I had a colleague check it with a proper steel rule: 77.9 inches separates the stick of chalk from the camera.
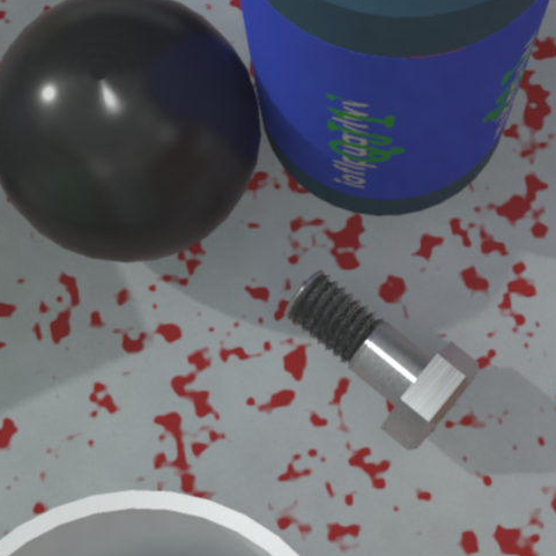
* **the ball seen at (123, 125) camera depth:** 10.6 inches
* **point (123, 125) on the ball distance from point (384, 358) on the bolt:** 3.4 inches
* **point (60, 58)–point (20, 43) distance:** 0.7 inches
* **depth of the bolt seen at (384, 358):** 11.8 inches
